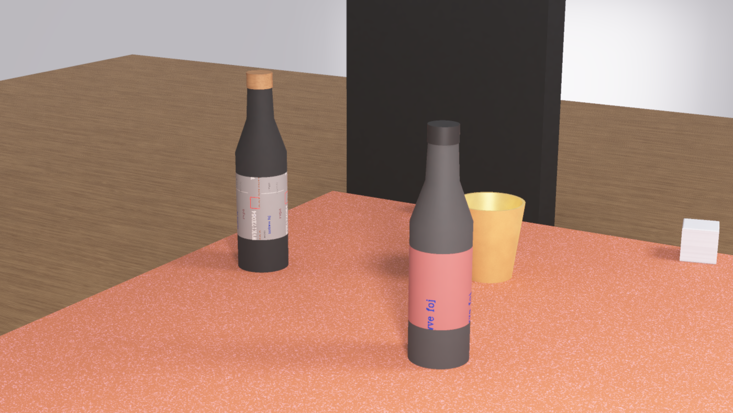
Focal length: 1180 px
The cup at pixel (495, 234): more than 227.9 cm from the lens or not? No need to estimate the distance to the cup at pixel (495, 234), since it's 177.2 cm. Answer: No.
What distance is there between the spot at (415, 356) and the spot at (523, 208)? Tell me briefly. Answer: The distance from the spot at (415, 356) to the spot at (523, 208) is 38.1 cm.
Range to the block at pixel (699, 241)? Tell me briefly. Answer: Seen from the camera, the block at pixel (699, 241) lies at a depth of 188.9 cm.
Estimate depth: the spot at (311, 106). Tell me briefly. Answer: The range from the camera to the spot at (311, 106) is 789.4 cm.
